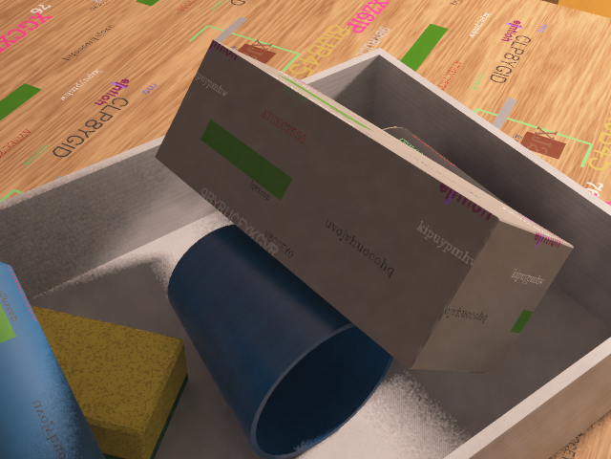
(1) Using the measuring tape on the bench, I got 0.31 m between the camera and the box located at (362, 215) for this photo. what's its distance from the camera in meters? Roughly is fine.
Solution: 0.31 m
